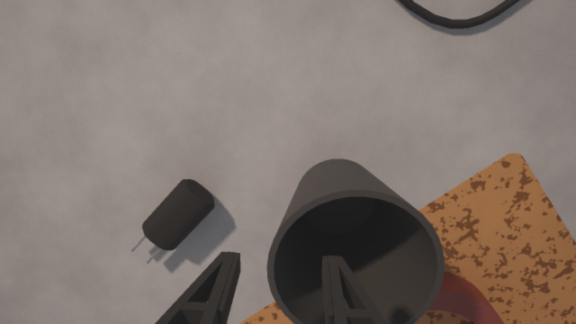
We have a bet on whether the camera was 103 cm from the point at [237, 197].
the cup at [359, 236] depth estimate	23 cm.
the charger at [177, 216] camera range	23 cm.
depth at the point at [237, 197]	24 cm.
